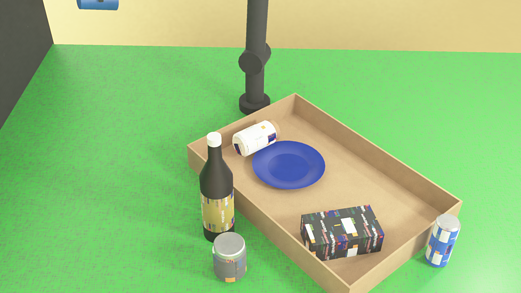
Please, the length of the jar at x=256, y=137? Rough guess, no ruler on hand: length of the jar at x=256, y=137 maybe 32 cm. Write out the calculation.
Depth: about 154.4 cm
Edge pixels: (234, 148), (278, 126)
Size in the image = sqrt((278 - 234)^2 + (148 - 126)^2) = 49 px
Focal length: about 550 px
Physical size = depth * size in the image / focal length = 154.4 * 49 / 550 = 13.8 cm
